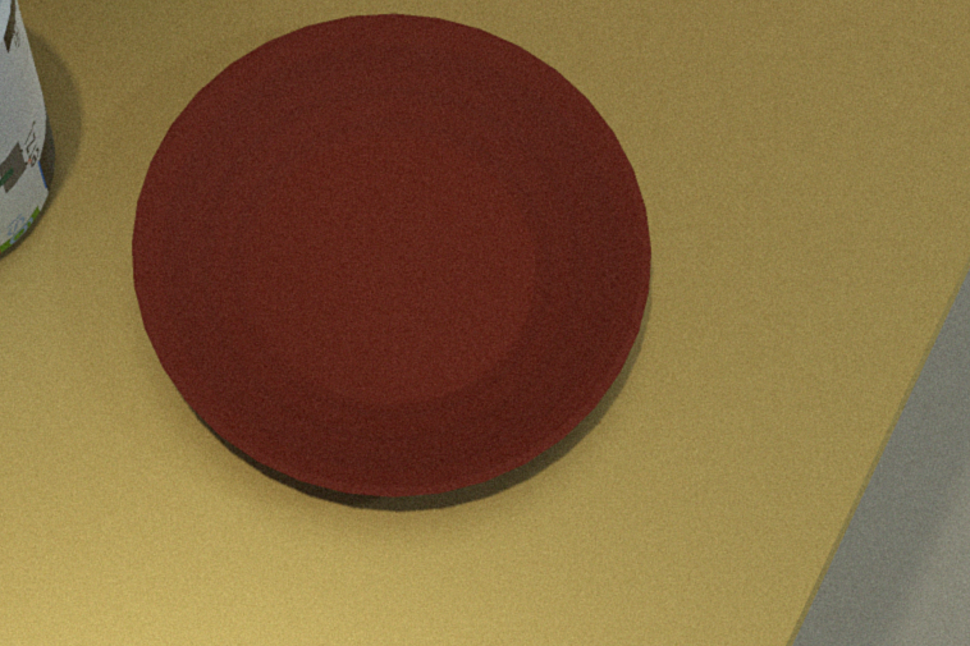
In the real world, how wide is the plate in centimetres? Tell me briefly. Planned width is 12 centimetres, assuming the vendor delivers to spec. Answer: 16 centimetres
